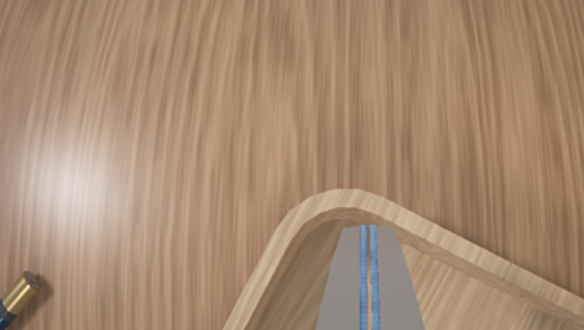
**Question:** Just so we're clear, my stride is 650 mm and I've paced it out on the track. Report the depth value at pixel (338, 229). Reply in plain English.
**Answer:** The z-distance from the camera to pixel (338, 229) is 218 mm.

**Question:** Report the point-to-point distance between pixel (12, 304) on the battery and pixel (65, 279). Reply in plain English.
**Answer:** In the real scene, pixel (12, 304) on the battery and pixel (65, 279) are separated by 39 mm, point to point.

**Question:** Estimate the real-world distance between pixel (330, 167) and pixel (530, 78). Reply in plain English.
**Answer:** The Euclidean distance from pixel (330, 167) to pixel (530, 78) measures 133 mm.

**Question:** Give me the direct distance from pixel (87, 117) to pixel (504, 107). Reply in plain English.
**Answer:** As the crow flies, pixel (87, 117) to pixel (504, 107) is 248 mm.

